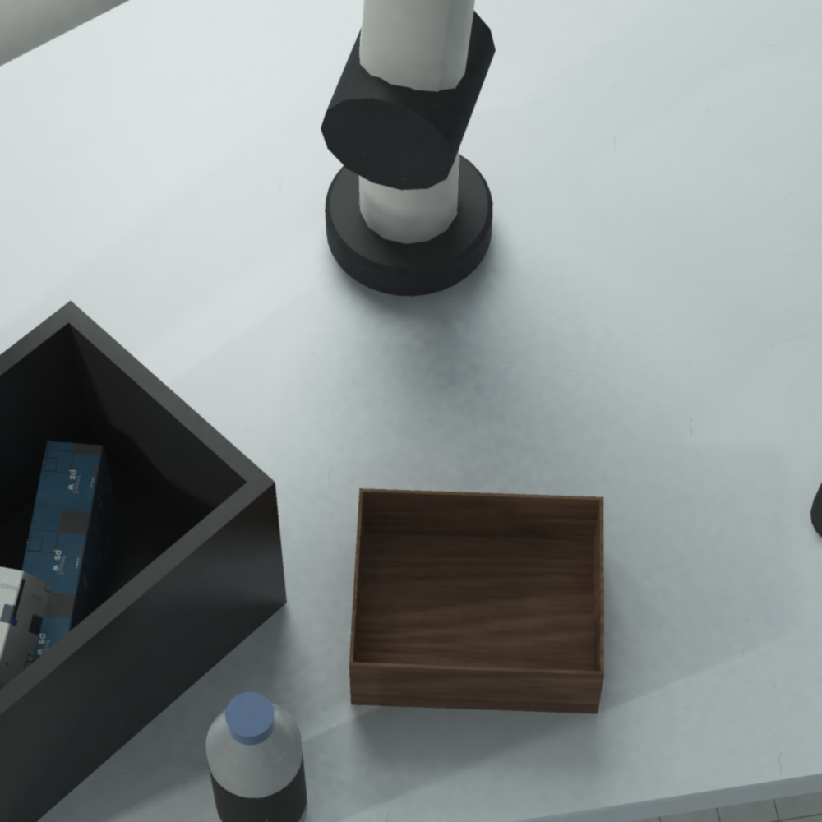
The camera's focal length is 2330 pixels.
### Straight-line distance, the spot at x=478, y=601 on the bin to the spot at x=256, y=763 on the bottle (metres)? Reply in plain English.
Close to 0.25 metres.

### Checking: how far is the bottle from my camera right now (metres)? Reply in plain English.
1.44 metres or so.

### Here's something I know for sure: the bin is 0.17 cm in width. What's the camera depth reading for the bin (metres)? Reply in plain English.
Roughly 1.63 metres from the viewpoint.

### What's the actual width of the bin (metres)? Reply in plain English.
It looks closer to 0.17 metres, so I'd double-check that 0.17 cm.

